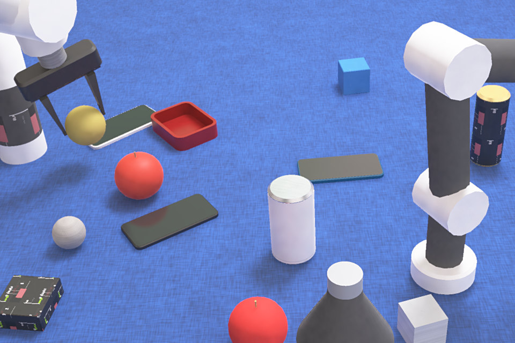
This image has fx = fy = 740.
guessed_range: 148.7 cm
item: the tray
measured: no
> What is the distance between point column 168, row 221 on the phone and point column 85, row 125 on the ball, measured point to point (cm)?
23.3
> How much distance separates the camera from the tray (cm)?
144.4
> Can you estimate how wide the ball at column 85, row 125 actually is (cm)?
6.9
